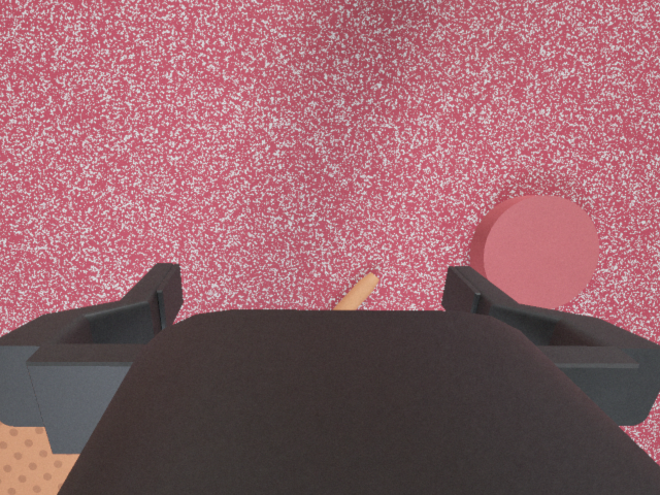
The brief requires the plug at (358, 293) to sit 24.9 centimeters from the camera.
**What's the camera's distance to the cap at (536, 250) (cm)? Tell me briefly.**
19.9 cm, roughly.

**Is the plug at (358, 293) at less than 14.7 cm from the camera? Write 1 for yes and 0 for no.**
0

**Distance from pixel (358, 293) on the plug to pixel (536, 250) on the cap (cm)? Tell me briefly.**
9.2 cm or so.

